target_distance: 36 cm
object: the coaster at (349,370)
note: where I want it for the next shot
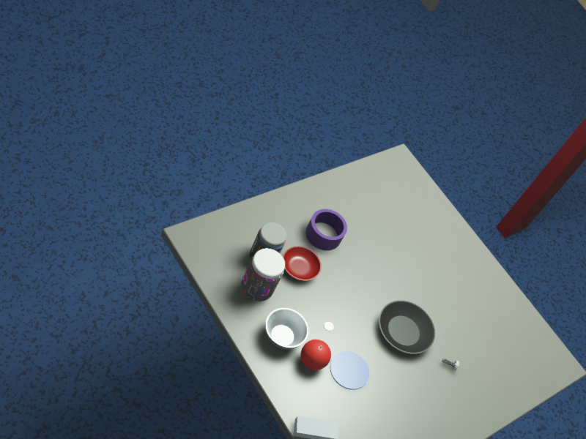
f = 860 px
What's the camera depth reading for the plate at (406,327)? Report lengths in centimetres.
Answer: 206 cm.
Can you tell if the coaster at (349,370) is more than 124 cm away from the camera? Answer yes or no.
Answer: Yes.
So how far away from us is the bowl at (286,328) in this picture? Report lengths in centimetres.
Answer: 197 cm.
